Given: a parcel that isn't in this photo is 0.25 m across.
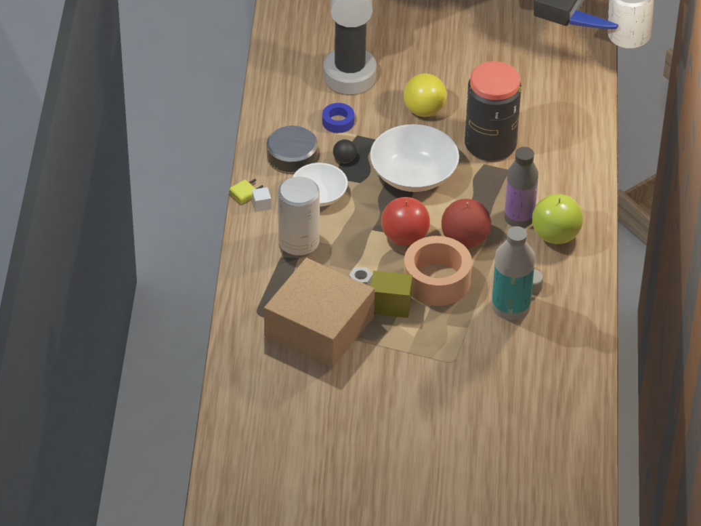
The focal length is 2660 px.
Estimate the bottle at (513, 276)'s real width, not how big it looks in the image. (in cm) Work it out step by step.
Distance from the camera ≈ 412.6 cm
Endpoints: (493, 271), (533, 274)
Span in the image = √((533 − 493)² + (274 − 271)²) = 40 px
Physical span = distance from the camera × span in the image / focal length = 412.6 × 40 / 2660 = 6.2 cm
